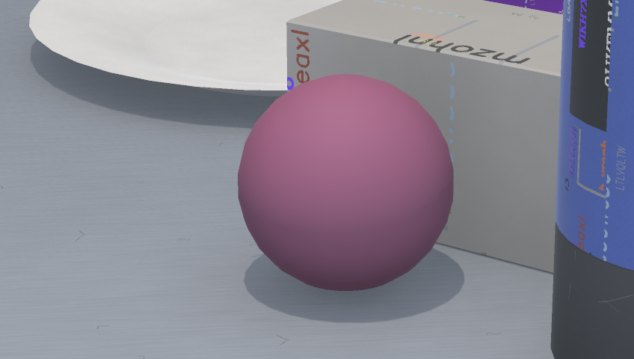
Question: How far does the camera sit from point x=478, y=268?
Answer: 63.4 cm

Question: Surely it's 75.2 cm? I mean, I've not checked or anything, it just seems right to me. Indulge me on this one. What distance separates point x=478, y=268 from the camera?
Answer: 63.4 cm

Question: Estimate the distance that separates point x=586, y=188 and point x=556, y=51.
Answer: 10 cm

